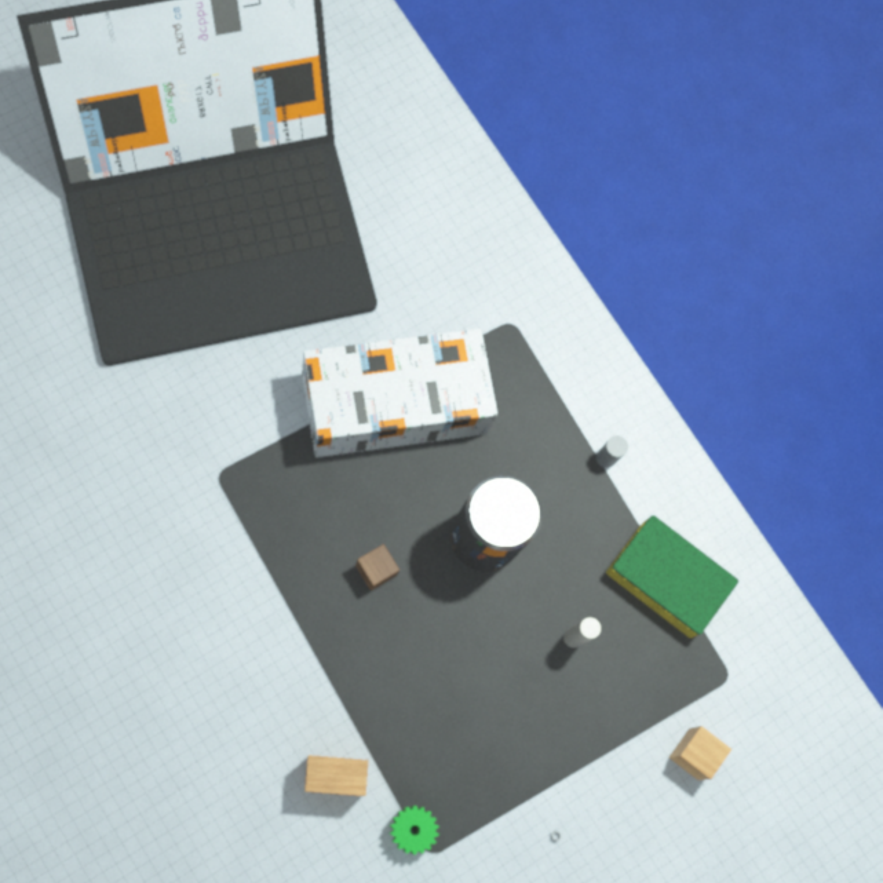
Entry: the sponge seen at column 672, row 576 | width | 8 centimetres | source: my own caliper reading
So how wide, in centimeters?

8 centimetres

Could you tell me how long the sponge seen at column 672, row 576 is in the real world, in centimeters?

about 11.5 centimetres

